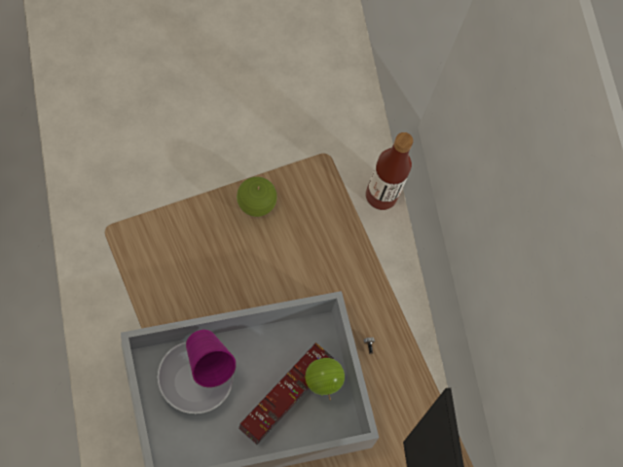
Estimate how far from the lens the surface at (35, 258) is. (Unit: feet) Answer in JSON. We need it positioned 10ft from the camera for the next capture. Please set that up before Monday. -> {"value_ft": 10.8}
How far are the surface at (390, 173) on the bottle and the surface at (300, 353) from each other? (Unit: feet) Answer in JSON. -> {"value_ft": 1.1}
